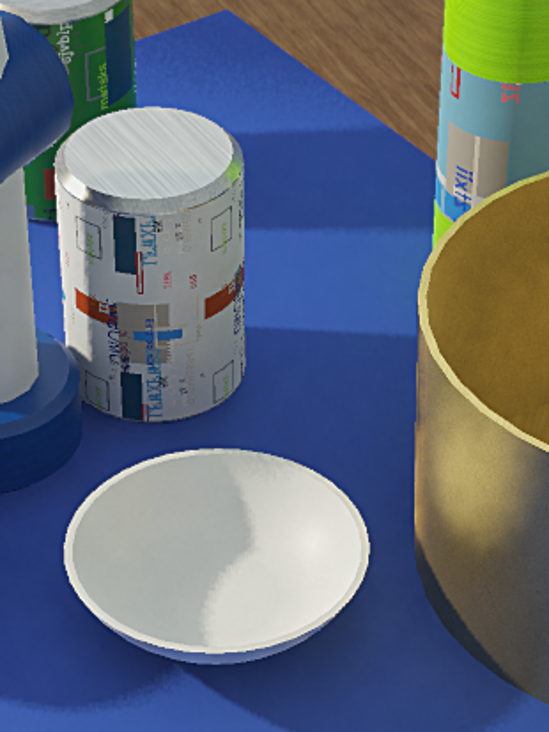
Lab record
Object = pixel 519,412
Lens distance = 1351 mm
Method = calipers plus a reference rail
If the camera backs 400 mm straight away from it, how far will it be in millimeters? 1751 mm.
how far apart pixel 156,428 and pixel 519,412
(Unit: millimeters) Around 200 mm.
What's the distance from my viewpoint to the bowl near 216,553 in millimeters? Around 1261 mm.
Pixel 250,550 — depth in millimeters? Around 1263 mm.
